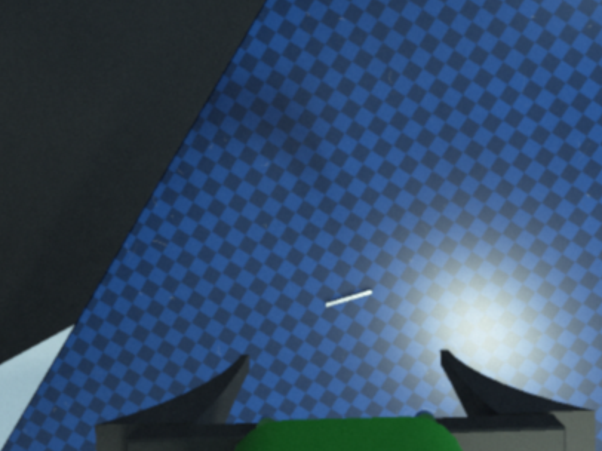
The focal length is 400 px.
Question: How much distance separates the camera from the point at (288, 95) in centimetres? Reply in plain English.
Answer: It's 25.2 centimetres away.

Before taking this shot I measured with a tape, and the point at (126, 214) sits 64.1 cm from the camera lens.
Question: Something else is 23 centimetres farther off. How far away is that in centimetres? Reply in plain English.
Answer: That would be 87.1 centimetres.

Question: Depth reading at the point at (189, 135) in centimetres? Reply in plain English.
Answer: The camera is 27.9 centimetres from the point at (189, 135).

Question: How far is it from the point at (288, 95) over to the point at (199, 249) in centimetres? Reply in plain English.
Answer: 12.1 centimetres

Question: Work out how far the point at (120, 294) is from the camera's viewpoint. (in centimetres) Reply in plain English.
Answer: 30 centimetres.

